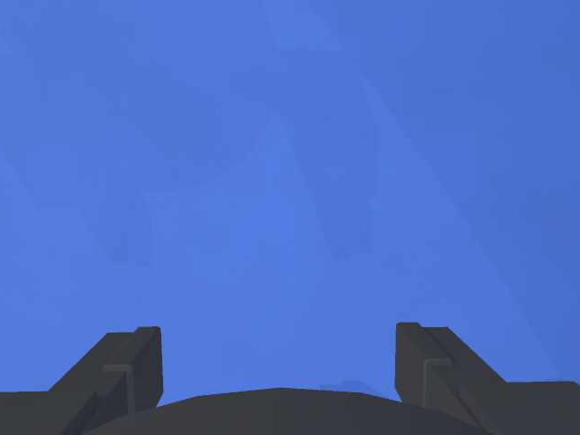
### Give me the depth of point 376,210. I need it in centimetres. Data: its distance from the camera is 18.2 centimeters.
It's 18.2 centimeters away.

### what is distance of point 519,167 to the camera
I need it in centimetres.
Depth: 18.4 centimeters.

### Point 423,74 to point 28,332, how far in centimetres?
19 centimeters

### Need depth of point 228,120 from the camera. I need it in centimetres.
17.6 centimeters from the camera.

